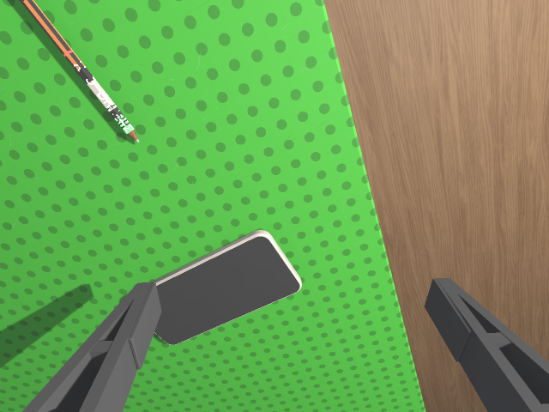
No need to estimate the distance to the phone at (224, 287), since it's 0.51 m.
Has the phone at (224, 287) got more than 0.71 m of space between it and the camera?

No.

